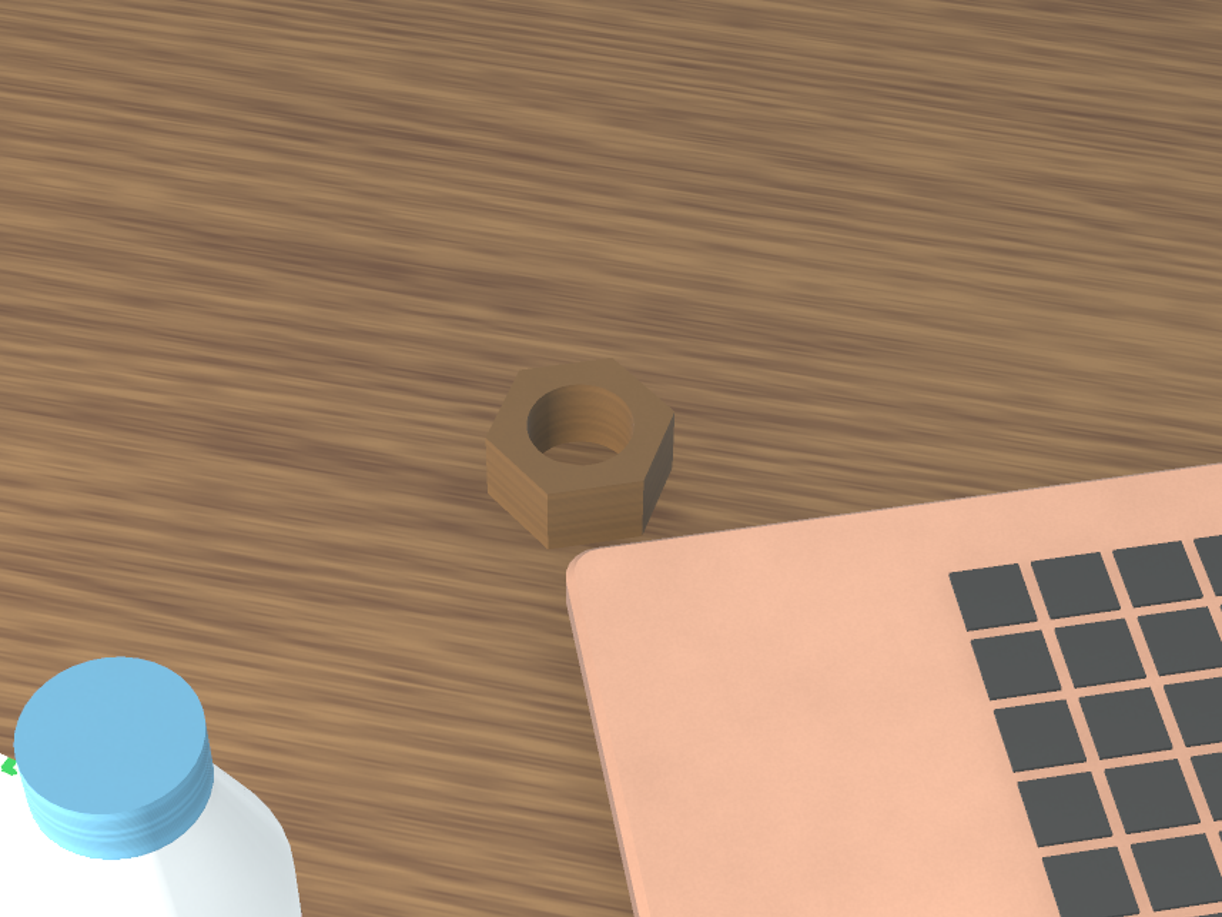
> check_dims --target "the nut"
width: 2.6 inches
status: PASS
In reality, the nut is 2.6 inches wide.
